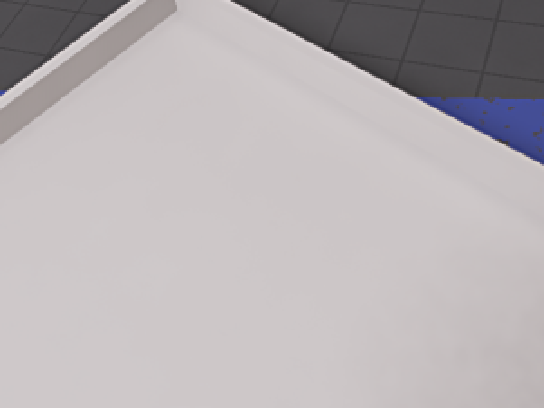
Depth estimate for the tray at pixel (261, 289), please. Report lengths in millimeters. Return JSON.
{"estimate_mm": 232}
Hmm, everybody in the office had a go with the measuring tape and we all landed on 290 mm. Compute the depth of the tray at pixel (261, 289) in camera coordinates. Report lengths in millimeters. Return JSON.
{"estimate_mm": 290}
